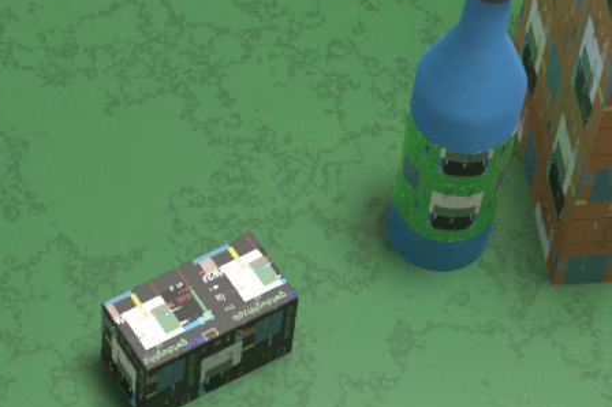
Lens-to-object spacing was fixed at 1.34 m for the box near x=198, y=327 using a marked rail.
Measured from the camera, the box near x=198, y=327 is 1.34 m away.
